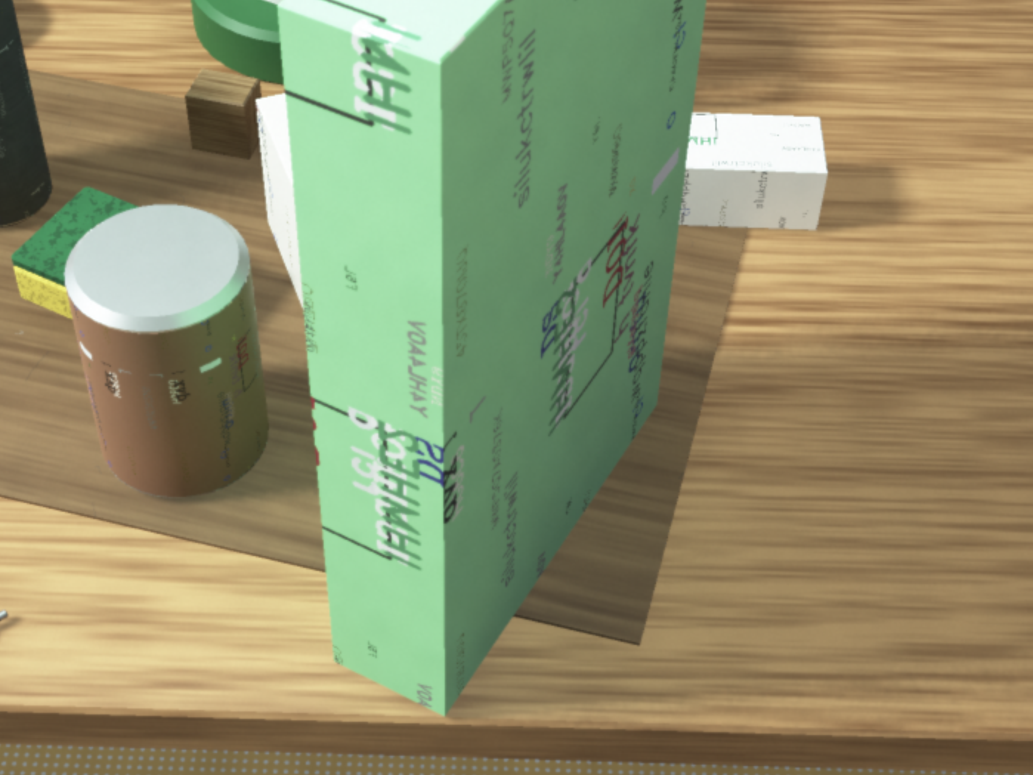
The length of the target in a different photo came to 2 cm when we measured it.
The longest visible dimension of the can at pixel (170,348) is 13 cm.
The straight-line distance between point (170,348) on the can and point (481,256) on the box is 20 cm.
